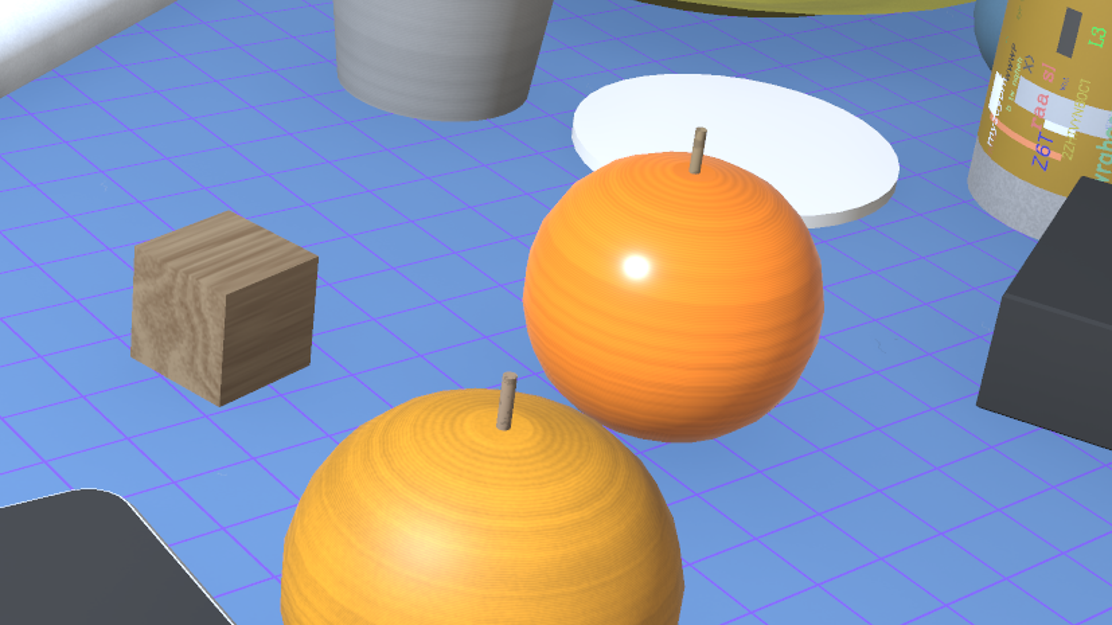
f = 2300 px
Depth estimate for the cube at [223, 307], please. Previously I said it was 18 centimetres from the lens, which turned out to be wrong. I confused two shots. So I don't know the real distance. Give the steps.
Physical size ≈ 4.0 cm
Edges: (132, 302), (314, 314)
Size in pixels = sqrt((314 - 132)^2 + (314 - 302)^2) = 182 px
Depth = focal length * physical size / size in pixels = 2300 * 4.0 / 182 = 50.5 cm
